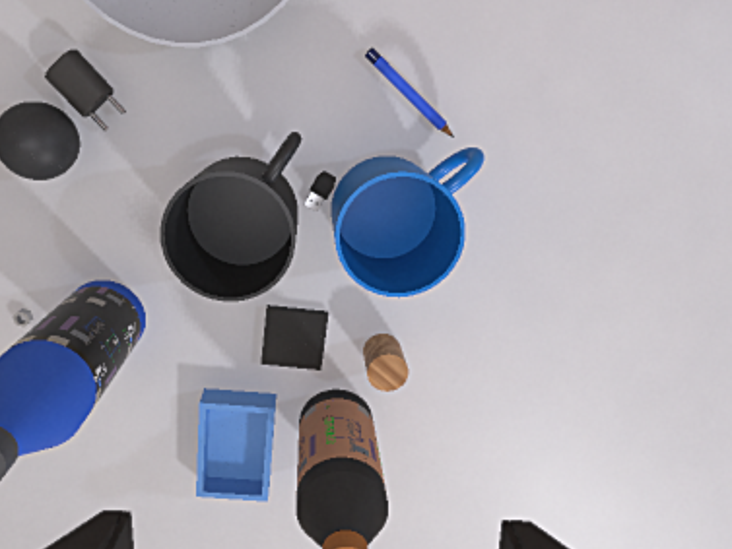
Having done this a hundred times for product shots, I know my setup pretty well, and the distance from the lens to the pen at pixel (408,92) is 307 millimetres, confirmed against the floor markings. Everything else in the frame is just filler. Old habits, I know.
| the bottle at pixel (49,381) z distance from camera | 238 millimetres. |
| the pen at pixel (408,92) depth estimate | 307 millimetres. |
